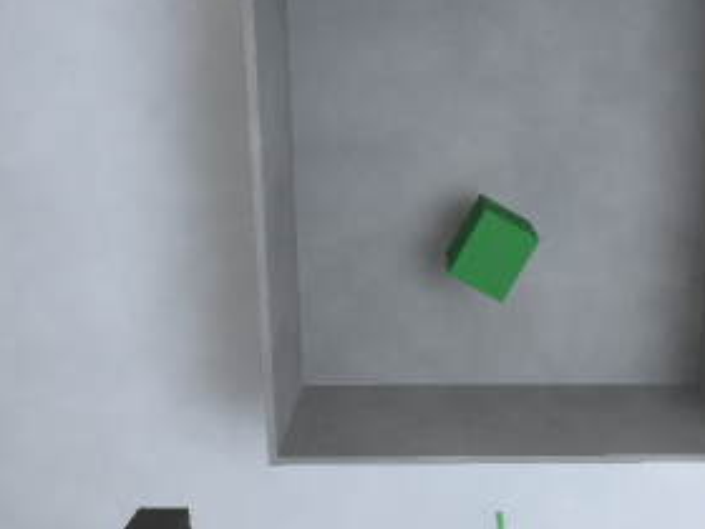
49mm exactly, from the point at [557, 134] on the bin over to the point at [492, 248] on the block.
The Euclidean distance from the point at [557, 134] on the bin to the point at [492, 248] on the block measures 49mm.
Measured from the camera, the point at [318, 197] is 291mm away.
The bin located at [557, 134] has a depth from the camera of 279mm.
